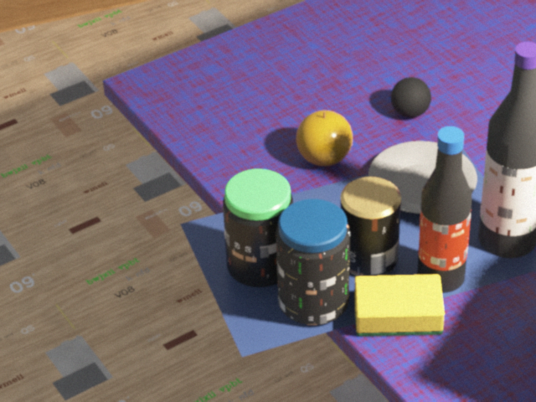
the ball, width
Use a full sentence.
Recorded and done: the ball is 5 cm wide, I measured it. Measured across, the ball comes to 5 cm.
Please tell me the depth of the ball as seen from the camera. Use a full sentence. The camera sees the ball at a depth of 191 cm.
